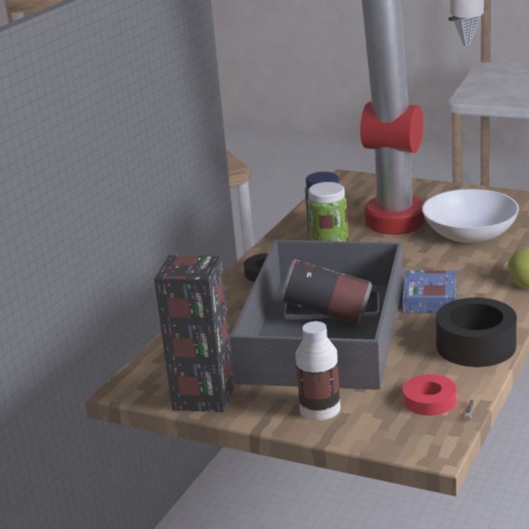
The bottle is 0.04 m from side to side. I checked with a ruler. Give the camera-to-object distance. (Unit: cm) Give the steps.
Real span = 4.0 cm, as given
Edges: (297, 372), (337, 369)
Span in the image = √((337 − 297)² + (372 − 369)²) = 40 px
Focal length ≈ 1150 px
Distance from the camera = focal length × real span / span in the image = 1150 × 4.0 / 40 = 115.0 cm
